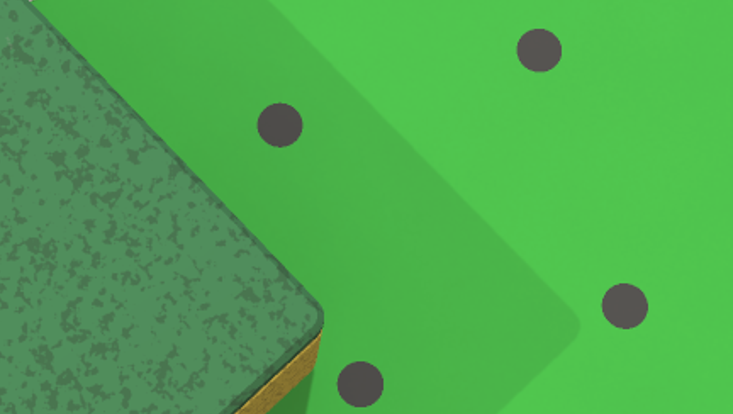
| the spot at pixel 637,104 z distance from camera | 404 millimetres |
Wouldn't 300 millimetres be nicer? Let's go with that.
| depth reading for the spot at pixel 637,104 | 404 millimetres |
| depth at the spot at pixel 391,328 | 395 millimetres |
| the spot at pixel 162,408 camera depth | 352 millimetres |
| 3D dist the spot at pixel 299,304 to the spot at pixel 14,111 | 48 millimetres |
